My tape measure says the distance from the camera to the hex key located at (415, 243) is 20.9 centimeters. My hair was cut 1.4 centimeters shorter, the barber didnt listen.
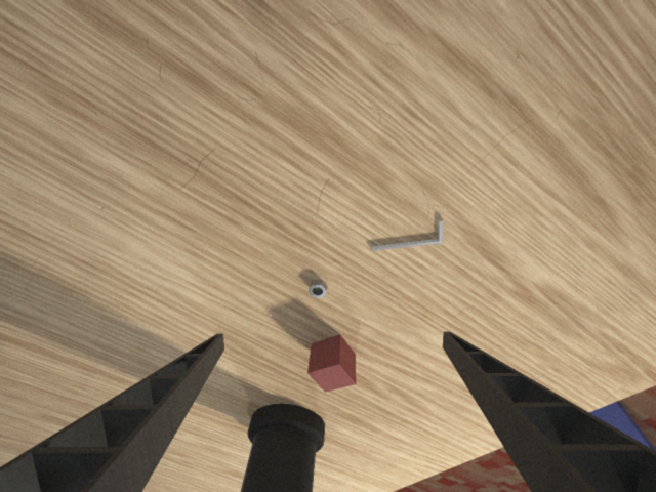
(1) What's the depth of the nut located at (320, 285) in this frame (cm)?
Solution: The distance from the camera to the nut located at (320, 285) is 23.1 centimeters.
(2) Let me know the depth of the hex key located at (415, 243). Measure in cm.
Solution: The depth of the hex key located at (415, 243) is 20.9 centimeters.
